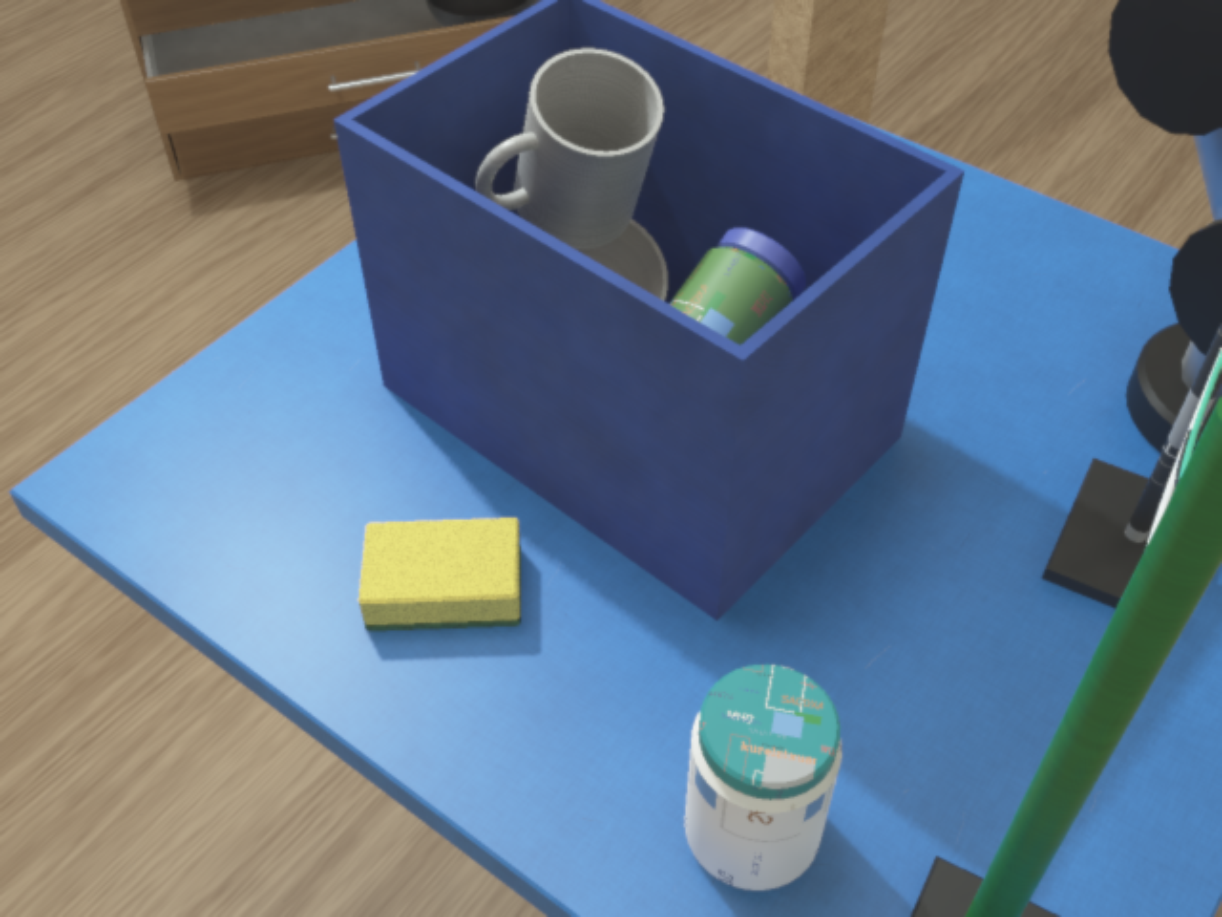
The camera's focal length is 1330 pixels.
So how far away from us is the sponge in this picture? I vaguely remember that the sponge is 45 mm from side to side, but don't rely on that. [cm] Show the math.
Real size ≈ 6.6 cm
Edges: (438, 520), (441, 627)
Apparent size = √((441 - 438)² + (627 - 520)²) = 107 px
Distance = focal length · real size / apparent size = 1330 · 6.6 / 107 = 82.0 cm
